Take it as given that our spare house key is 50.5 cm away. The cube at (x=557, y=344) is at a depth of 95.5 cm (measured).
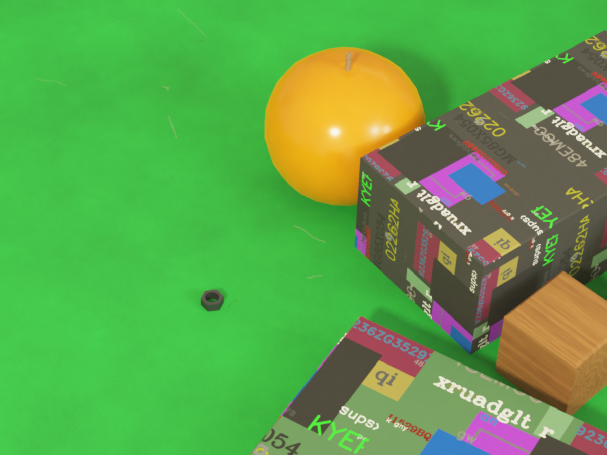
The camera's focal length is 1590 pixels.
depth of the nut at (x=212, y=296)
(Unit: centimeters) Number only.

104.7

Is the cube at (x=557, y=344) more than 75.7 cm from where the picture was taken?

yes

